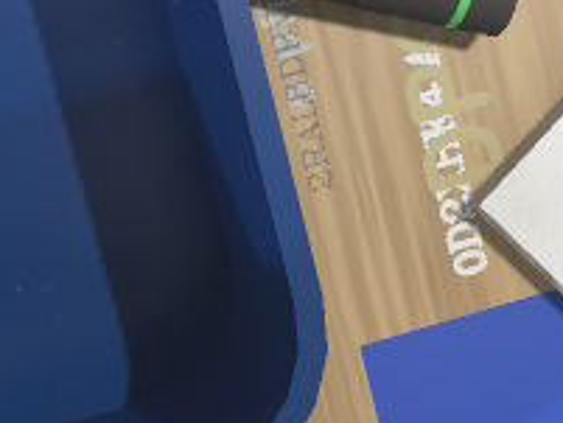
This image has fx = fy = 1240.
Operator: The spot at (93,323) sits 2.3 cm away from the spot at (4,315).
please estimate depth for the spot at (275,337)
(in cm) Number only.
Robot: 27
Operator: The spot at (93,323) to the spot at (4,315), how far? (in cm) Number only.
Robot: 2.3
